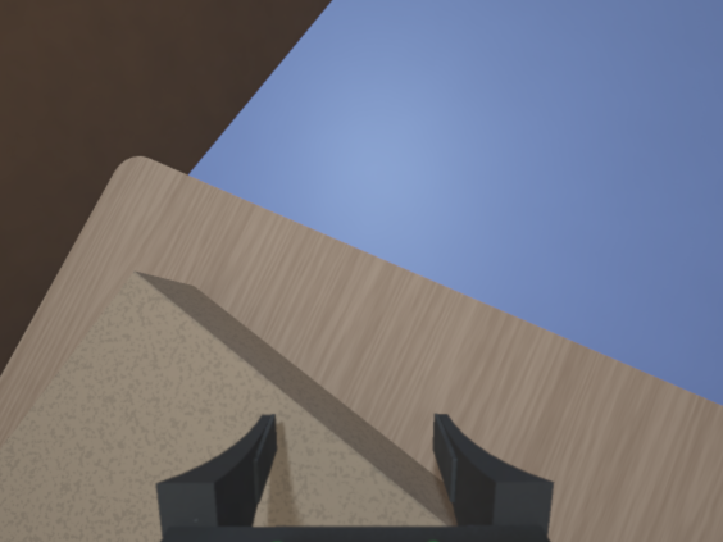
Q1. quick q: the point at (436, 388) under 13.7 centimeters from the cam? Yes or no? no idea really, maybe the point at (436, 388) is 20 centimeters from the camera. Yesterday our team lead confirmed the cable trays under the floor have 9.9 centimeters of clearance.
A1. No.

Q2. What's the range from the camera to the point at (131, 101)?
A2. About 51.6 centimeters.

